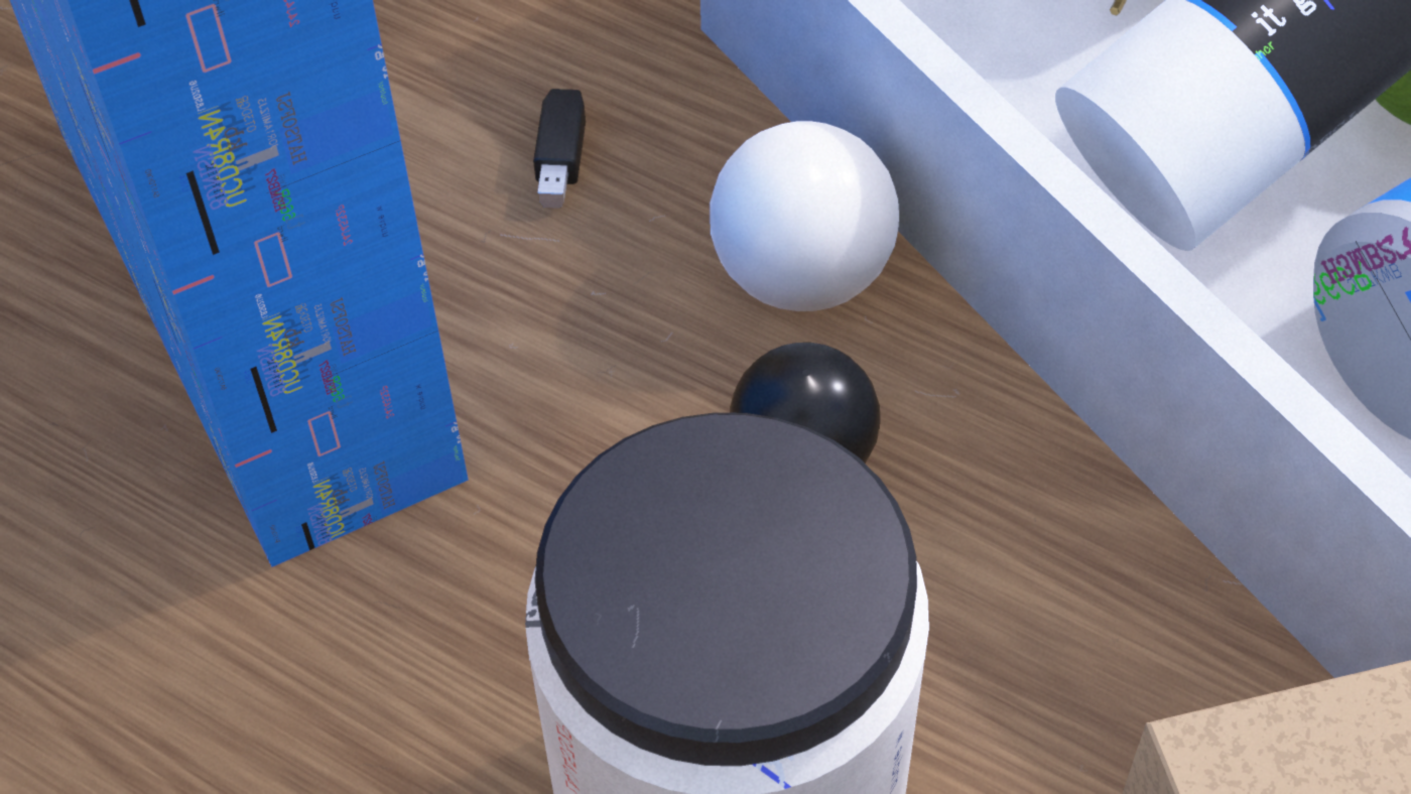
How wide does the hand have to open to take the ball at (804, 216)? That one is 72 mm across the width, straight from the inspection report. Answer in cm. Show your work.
Physical size ≈ 7.2 cm (as stated)
No estimate is needed, so the answer is 7.2 cm.
